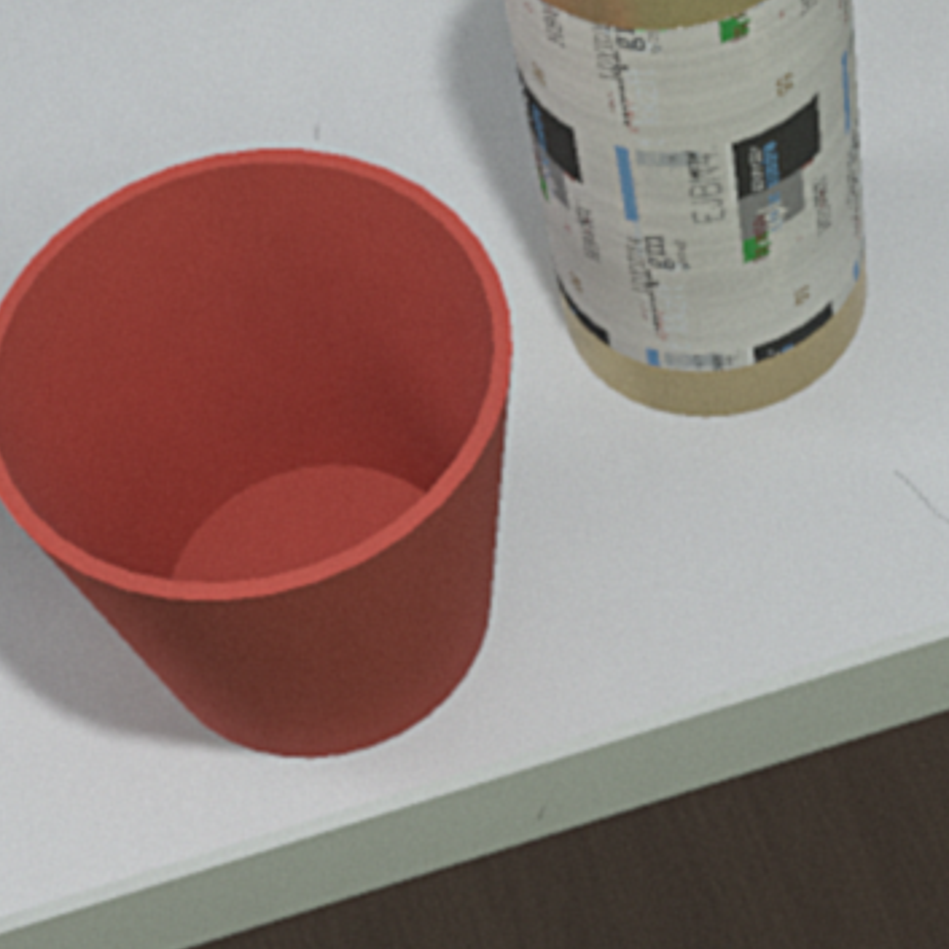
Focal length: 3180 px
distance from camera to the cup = 58.1 cm
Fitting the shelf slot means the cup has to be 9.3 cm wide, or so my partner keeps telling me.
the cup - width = 8.6 cm
